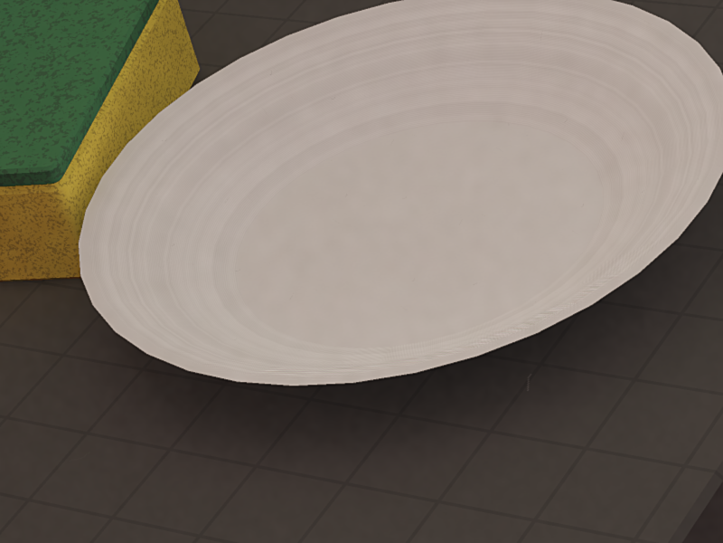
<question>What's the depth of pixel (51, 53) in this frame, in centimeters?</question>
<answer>About 92.4 cm</answer>
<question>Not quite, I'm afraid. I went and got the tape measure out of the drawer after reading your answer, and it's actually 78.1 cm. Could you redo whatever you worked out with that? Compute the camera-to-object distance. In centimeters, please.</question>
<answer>78.1 cm</answer>
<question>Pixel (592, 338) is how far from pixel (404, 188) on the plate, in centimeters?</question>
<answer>About 8 cm</answer>
